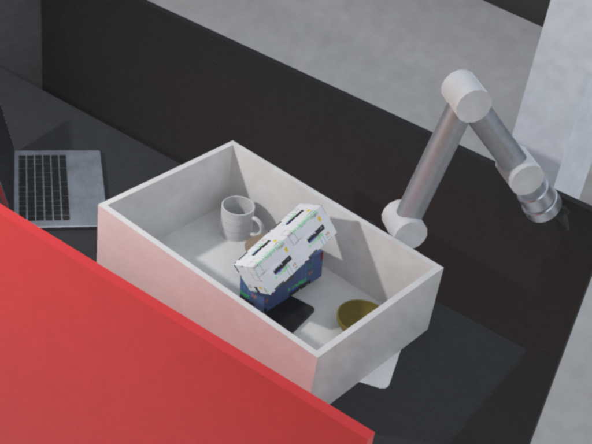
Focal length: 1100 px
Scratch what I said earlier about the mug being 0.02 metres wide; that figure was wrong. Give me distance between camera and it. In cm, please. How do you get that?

Actual span ≈ 8.7 cm
Edges: (220, 219), (258, 219)
Span in the image = 258 − 220 = 38 px
Depth = focal length × actual span ÷ span in the image = 1100 × 8.7 ÷ 38 = 251.8 cm
